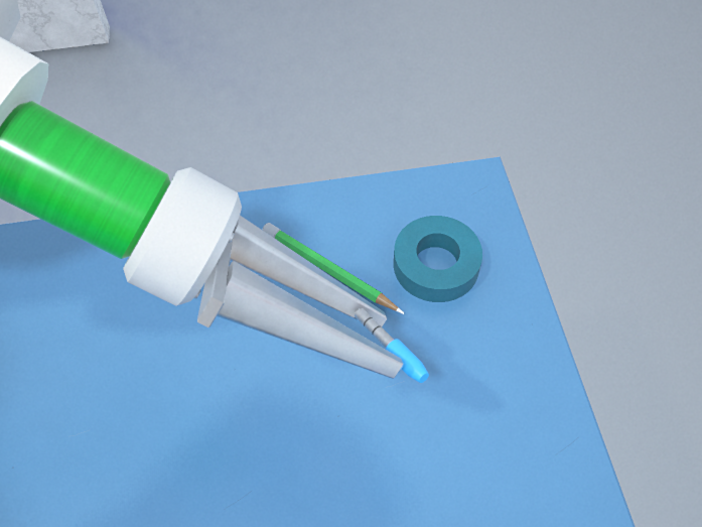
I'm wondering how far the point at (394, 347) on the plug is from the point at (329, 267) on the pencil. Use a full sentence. The 3D distance between the point at (329, 267) on the pencil and the point at (394, 347) on the plug comes to 17 centimeters.
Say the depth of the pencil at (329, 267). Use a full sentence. The z-distance from the camera to the pencil at (329, 267) is 54 centimeters.
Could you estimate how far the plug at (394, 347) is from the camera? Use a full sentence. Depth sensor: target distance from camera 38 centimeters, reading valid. The camera sees the plug at (394, 347) at a depth of 38 centimeters.
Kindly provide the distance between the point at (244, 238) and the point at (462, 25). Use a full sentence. The 3D distance between the point at (244, 238) and the point at (462, 25) comes to 182 centimeters.
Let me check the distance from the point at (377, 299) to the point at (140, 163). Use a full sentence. The distance from the point at (377, 299) to the point at (140, 163) is 24 centimeters.
